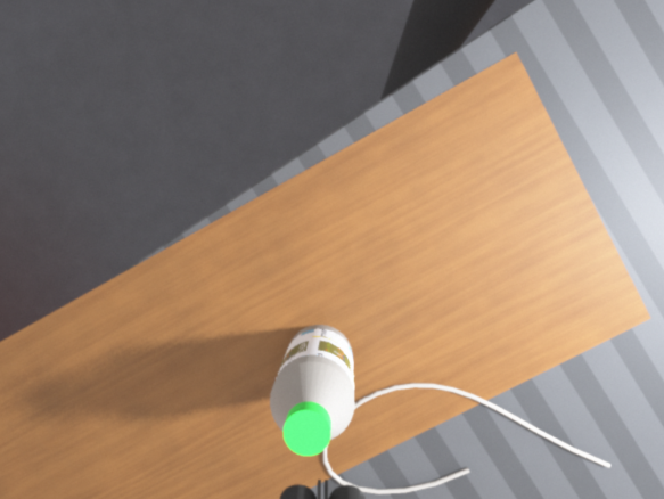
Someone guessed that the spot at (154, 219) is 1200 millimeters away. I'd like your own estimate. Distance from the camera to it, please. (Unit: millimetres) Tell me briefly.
The range from the camera to the spot at (154, 219) is 1364 millimeters.
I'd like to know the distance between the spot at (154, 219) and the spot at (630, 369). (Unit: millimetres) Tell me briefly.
A string stretched from the spot at (154, 219) to the spot at (630, 369) would measure 1238 millimeters.
